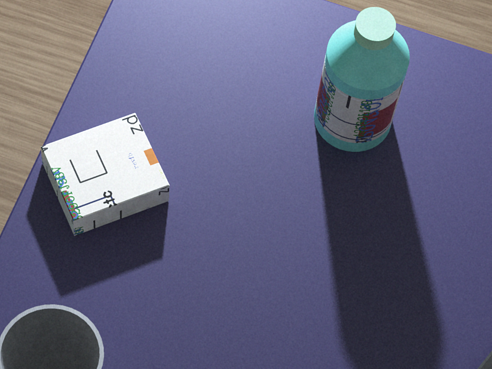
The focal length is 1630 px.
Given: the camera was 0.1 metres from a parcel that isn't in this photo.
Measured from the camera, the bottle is 1.24 metres away.
